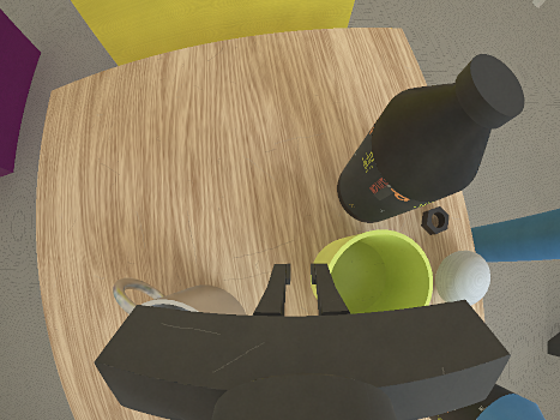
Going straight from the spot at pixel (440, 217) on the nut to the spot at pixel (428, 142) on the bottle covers 18.1 centimeters.
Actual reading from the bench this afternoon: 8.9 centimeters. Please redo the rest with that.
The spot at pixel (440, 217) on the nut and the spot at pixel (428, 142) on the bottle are 8.9 centimeters apart.
